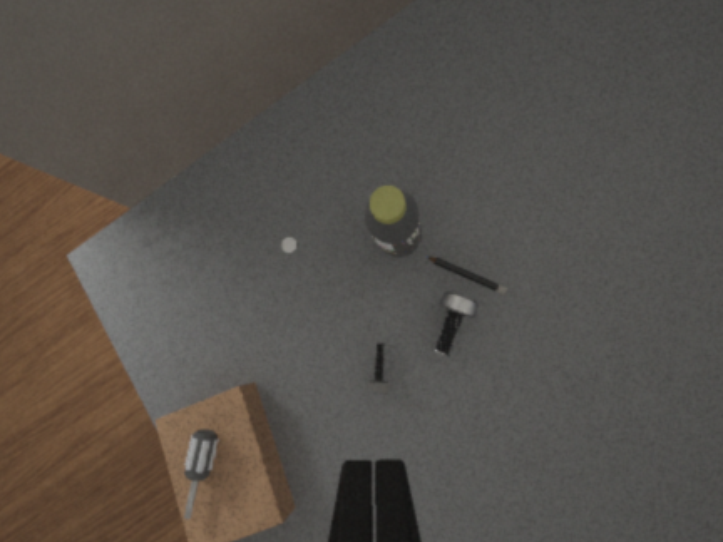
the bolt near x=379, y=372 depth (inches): 17
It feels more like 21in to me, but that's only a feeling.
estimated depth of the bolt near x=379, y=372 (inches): 17
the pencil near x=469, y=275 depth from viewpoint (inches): 17
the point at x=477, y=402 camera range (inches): 17
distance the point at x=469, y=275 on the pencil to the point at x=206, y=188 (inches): 13
